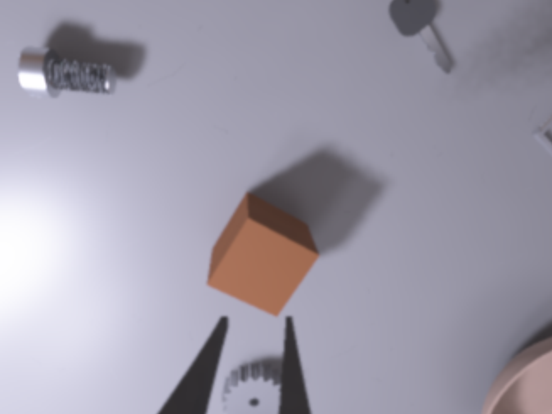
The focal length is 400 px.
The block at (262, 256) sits 23 centimetres from the camera.
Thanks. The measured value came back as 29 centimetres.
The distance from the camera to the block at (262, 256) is 29 centimetres.
